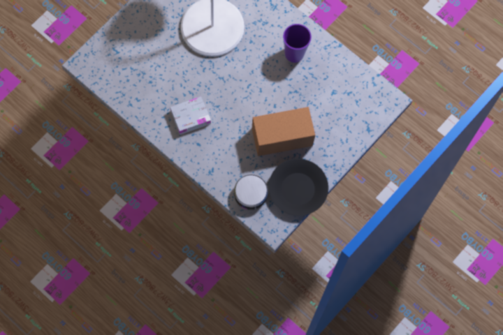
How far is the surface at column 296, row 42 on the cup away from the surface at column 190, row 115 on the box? 1.1 ft or so.
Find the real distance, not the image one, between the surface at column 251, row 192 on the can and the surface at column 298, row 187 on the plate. Around 0.4 ft.
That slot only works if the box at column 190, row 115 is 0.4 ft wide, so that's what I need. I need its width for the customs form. Just about 0.3 ft.
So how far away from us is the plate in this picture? It's about 9.3 ft away.
